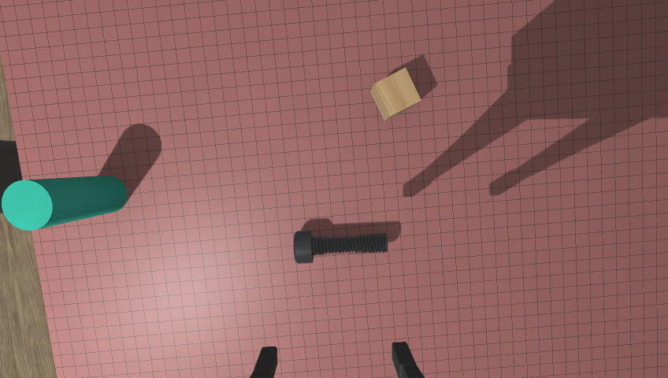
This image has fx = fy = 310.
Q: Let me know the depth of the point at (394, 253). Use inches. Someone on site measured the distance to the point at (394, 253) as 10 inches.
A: 10 inches.
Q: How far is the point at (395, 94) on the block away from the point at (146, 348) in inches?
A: 11.2 inches.
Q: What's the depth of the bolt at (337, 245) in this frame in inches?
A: 9.3 inches.
